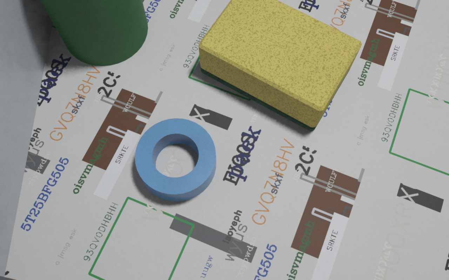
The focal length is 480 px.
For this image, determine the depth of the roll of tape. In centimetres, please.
Roughly 33.9 centimeters.
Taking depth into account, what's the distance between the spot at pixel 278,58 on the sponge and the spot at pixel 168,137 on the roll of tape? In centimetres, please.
Around 9.5 centimeters.
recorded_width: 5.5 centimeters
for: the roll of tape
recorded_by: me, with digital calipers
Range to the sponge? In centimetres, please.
It's 33.6 centimeters away.
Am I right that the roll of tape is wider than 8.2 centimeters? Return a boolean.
False
